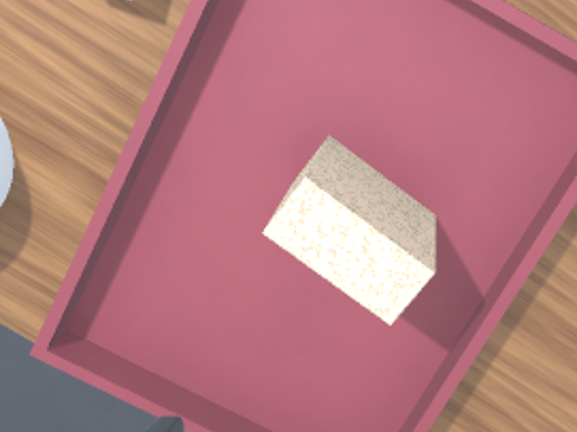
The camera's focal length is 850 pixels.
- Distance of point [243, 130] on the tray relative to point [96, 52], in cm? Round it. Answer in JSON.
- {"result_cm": 9}
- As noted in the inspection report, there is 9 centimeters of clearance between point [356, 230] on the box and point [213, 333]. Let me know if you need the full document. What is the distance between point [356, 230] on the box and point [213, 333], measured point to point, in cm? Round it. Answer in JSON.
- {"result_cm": 9}
